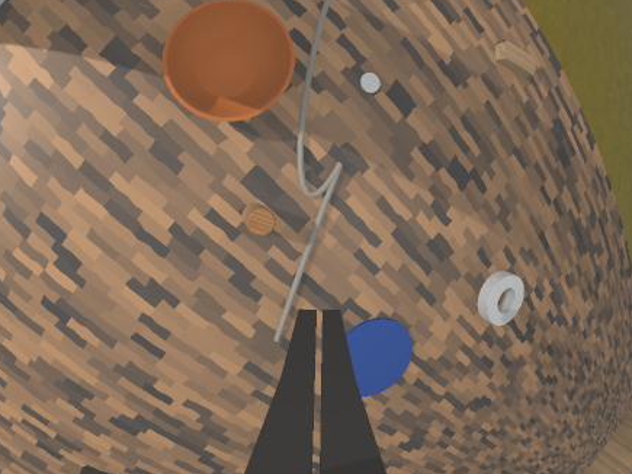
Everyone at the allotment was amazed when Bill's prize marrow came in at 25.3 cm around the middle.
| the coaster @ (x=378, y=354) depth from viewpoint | 35.8 cm |
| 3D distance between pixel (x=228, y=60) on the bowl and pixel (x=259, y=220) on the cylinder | 13.2 cm |
